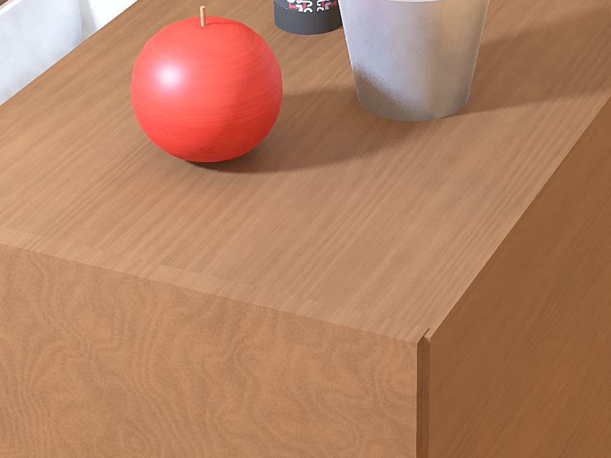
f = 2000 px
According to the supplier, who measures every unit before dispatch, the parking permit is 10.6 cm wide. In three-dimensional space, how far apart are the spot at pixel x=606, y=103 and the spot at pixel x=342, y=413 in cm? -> around 27 cm
